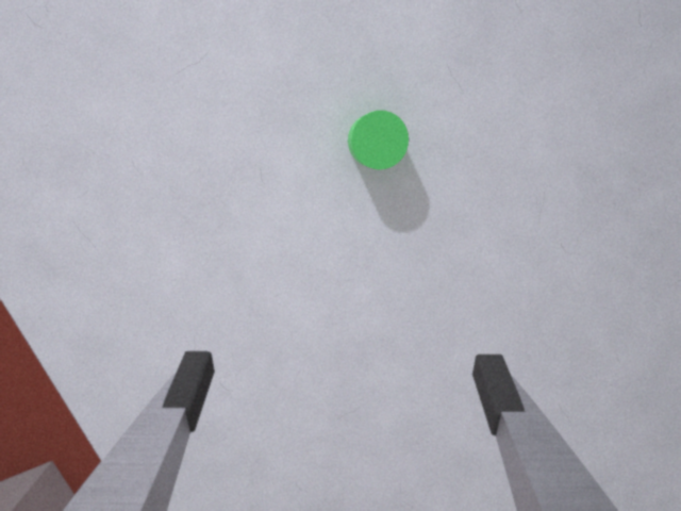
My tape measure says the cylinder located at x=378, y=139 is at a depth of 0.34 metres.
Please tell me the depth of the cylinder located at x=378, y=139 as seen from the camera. 0.34 metres
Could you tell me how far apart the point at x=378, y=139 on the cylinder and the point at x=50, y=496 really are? 1.362 metres
